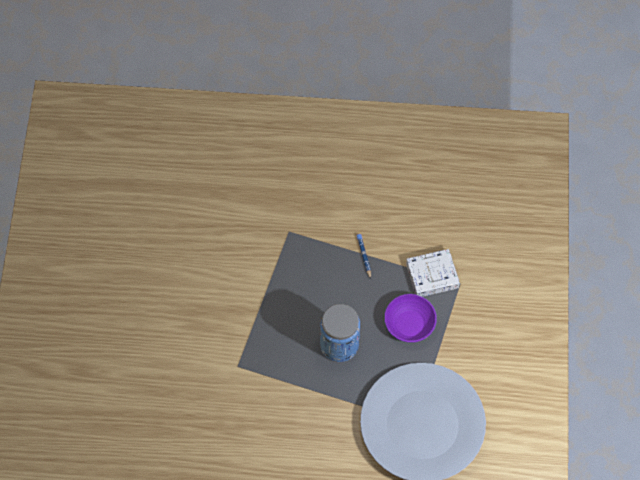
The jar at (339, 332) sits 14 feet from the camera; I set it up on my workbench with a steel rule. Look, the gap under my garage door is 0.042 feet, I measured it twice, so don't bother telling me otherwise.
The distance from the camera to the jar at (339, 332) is 14 feet.
